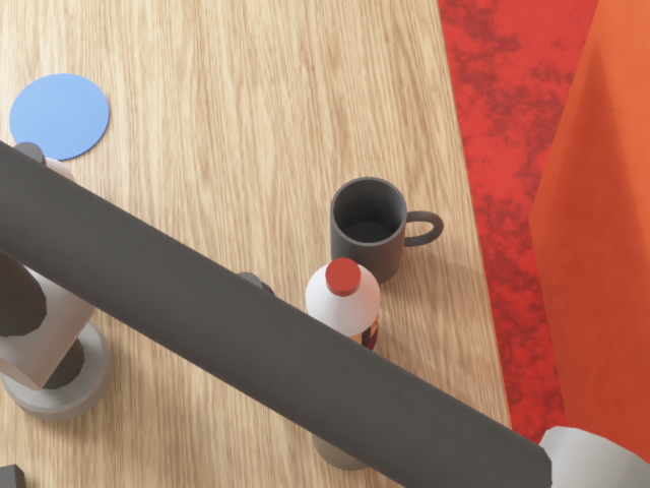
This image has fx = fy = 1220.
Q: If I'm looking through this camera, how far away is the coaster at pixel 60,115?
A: I'd say 1260 mm.
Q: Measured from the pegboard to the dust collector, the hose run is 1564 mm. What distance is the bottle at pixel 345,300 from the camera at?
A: Estimated at 1029 mm.
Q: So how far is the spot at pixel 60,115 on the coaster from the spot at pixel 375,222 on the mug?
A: The distance is about 347 mm.
